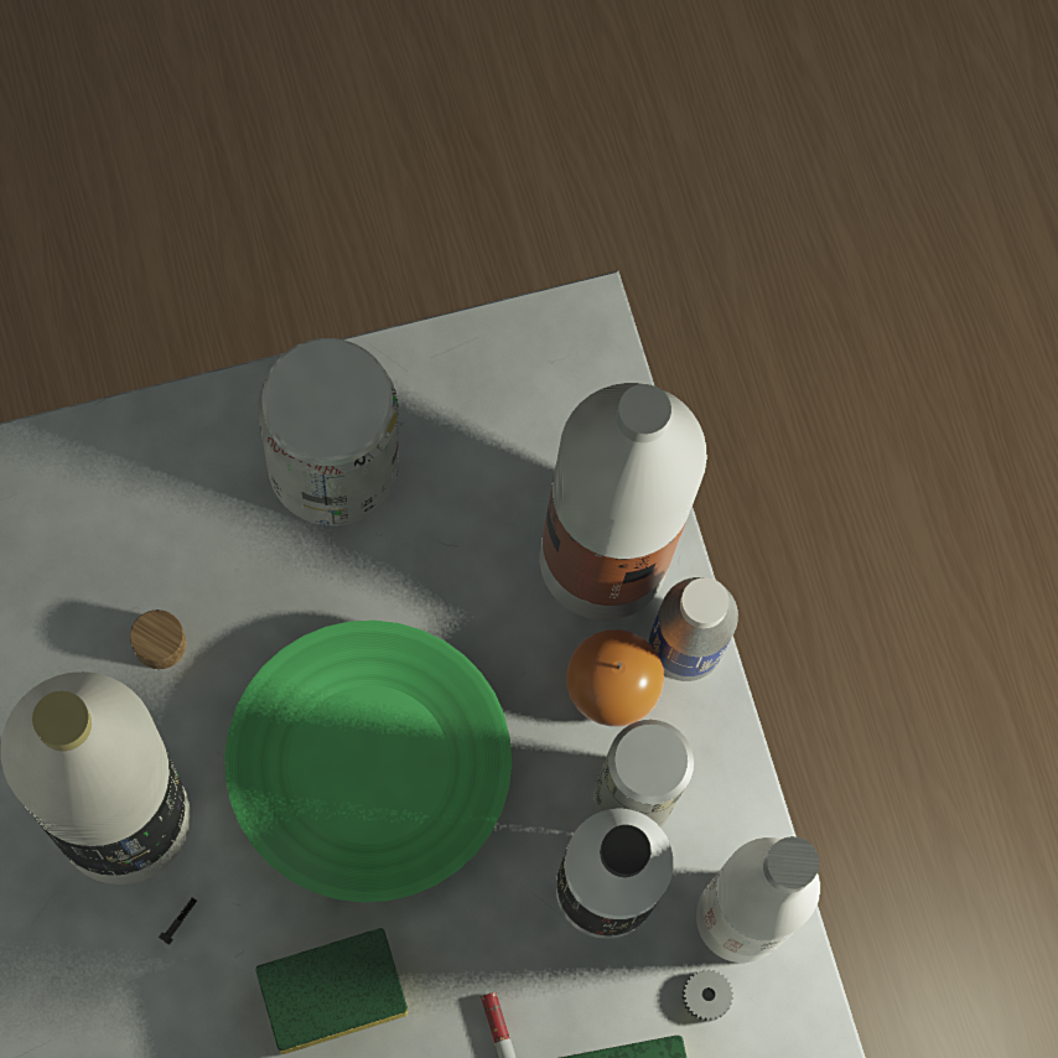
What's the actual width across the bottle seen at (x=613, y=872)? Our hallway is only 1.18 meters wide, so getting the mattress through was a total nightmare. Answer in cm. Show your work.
Distance ≈ 153.2 cm
Opposite edges: (567, 850), (661, 897)
Apparent size = √((661 − 567)² + (897 − 850)²) = 105 px
Focal length ≈ 2500 px
True size = distance × apparent size ÷ focal length = 153.2 × 105 ÷ 2500 = 6.4 cm
